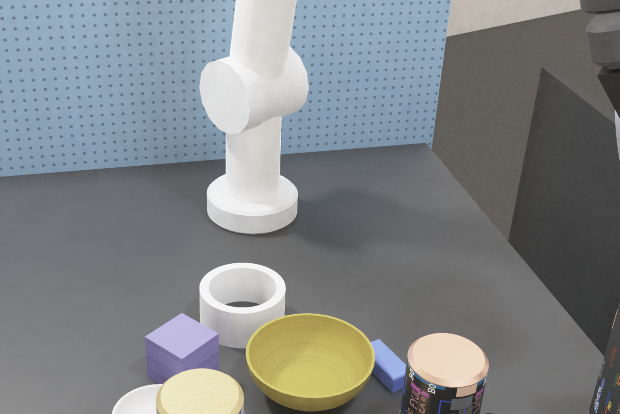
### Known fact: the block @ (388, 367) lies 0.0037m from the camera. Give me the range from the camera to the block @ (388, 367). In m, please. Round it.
It looks closer to 0.92m, so I'd double-check that 0.0037m.

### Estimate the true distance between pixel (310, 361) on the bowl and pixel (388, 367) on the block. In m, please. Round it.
0.09m

